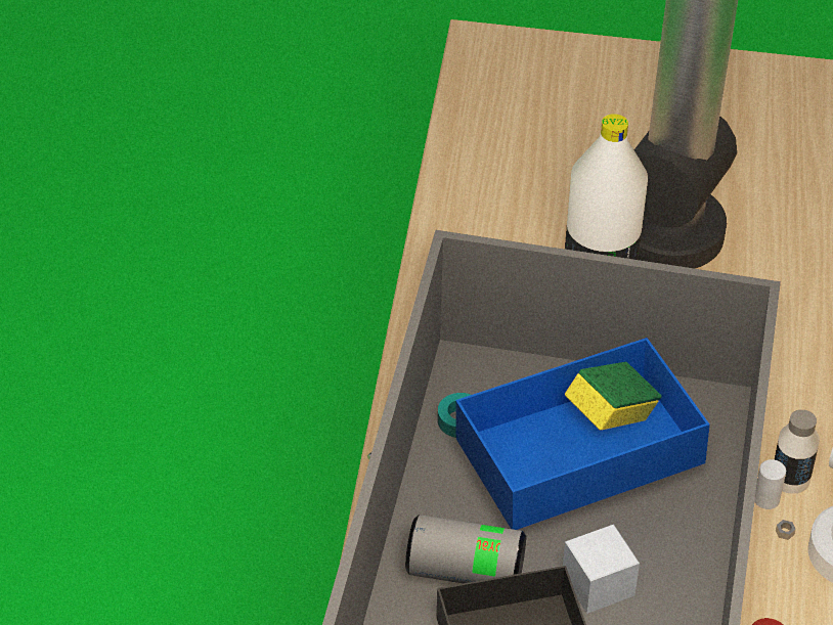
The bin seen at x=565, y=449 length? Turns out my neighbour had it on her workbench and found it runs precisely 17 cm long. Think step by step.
Actual size ≈ 17.0 cm (from the question)
There's nothing to calculate: the length is 17.0 cm.
